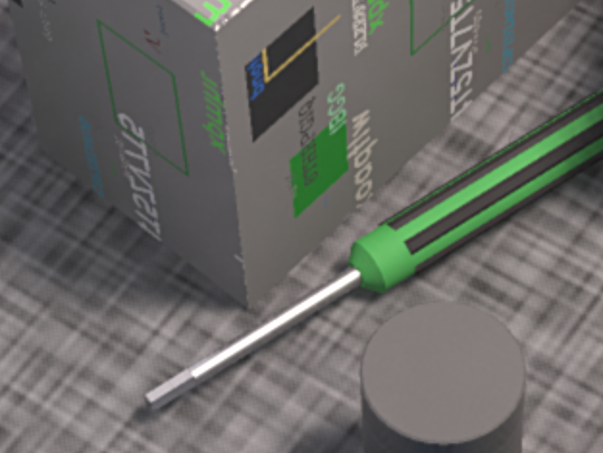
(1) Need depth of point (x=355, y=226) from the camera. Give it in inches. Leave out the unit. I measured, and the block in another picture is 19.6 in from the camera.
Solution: 19.9
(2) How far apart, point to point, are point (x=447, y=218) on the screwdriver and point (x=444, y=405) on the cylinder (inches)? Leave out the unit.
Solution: 2.7
